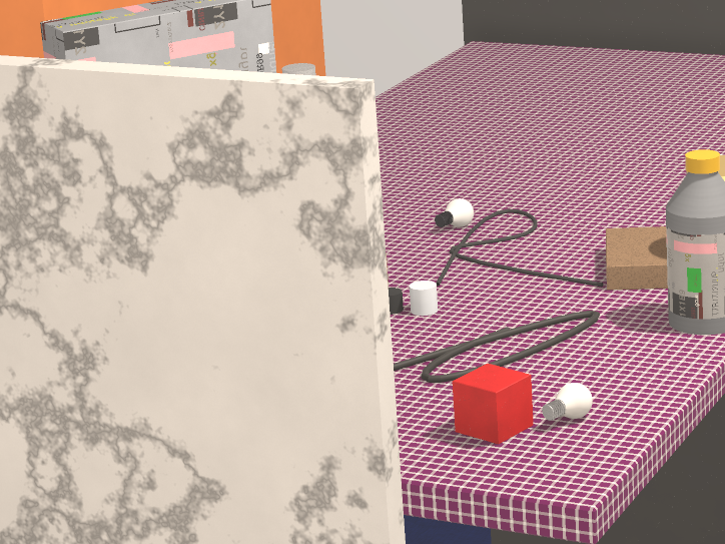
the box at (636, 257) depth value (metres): 2.1
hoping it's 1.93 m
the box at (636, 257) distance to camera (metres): 2.1
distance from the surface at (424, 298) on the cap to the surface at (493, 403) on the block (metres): 0.3
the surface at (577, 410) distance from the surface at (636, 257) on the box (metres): 0.33
